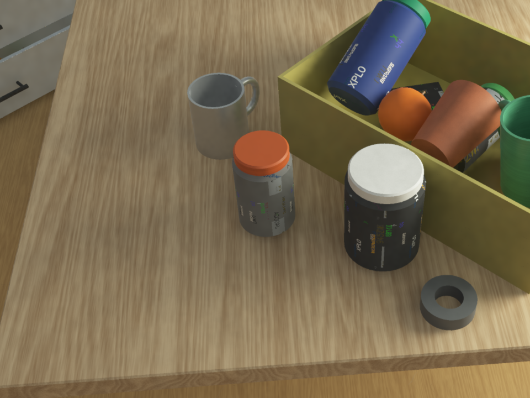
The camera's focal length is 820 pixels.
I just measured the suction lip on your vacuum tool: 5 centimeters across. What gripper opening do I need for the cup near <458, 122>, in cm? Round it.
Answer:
7 centimeters
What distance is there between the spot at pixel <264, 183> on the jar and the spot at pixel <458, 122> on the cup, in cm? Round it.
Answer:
23 centimeters
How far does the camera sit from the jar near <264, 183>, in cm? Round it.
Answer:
92 centimeters
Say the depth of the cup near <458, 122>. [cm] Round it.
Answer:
94 centimeters
